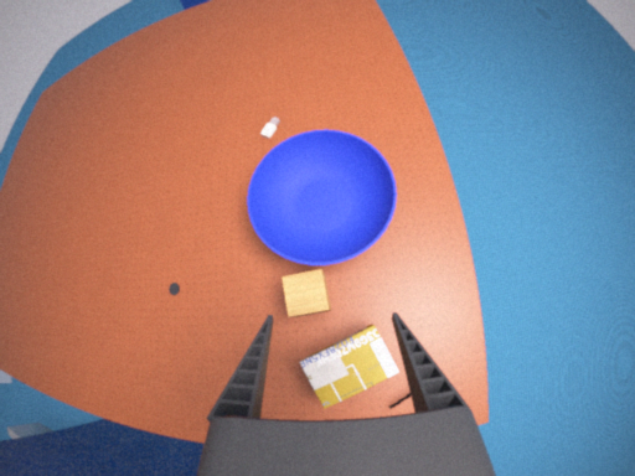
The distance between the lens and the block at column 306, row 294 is 29.7cm.
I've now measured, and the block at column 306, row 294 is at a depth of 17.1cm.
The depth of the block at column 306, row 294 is 17.1cm.
